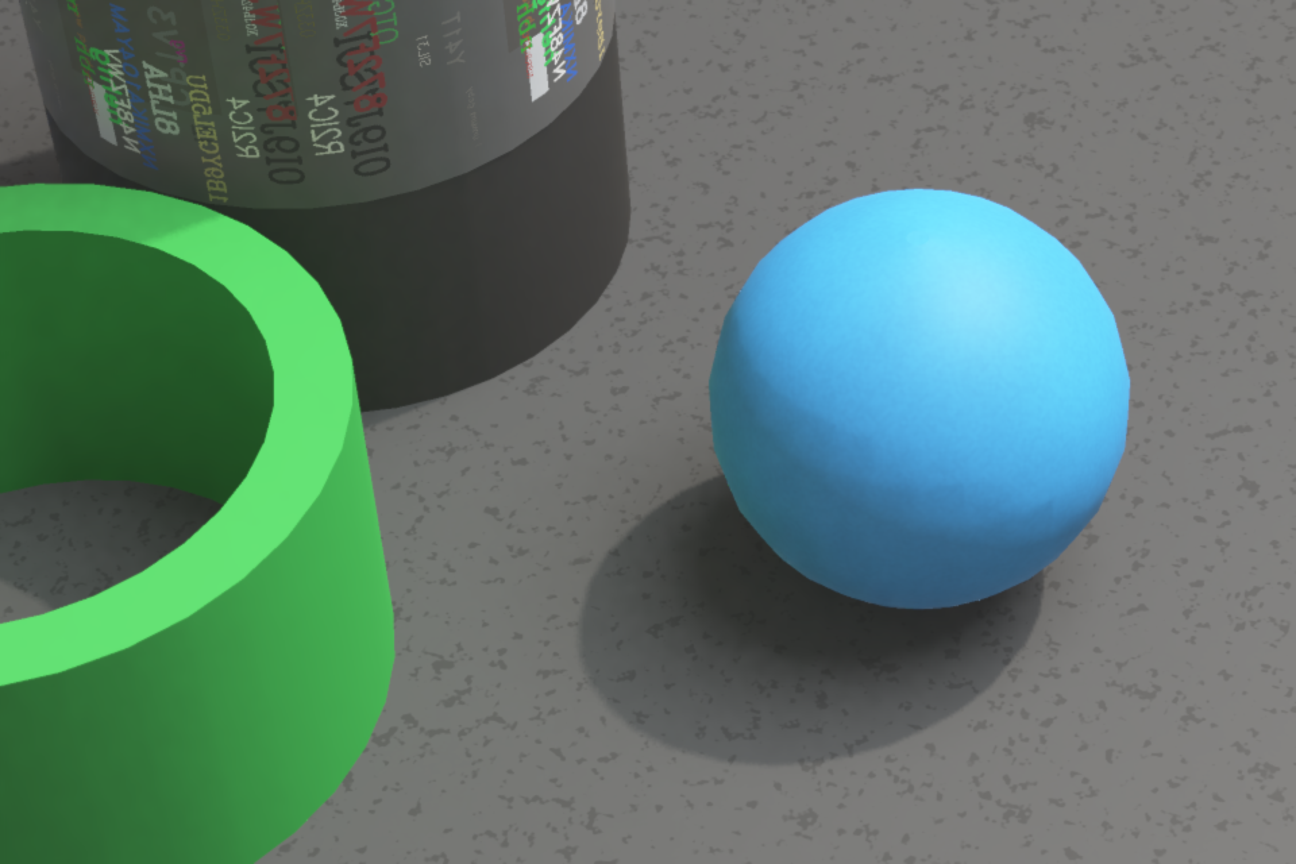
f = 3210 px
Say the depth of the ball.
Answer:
About 40.7 cm
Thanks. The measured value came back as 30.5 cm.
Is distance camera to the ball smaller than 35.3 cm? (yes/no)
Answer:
Yes
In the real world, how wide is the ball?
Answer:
About 4.2 cm
